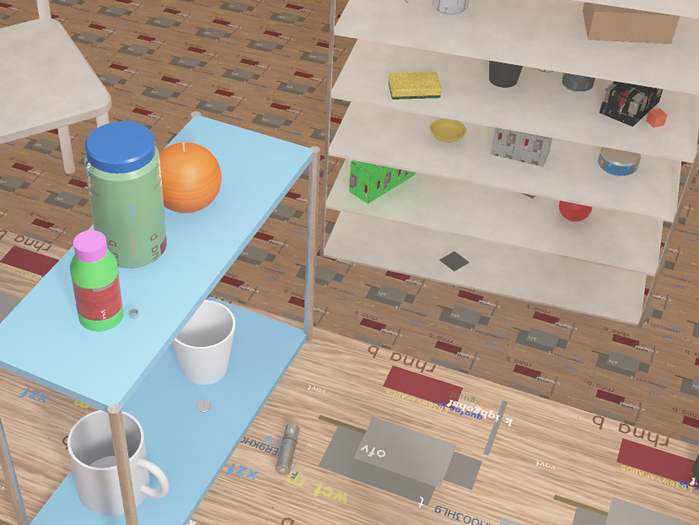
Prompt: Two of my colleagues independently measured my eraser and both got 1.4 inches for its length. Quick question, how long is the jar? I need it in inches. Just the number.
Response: 5.8

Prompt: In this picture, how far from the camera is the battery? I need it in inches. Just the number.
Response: 51.4

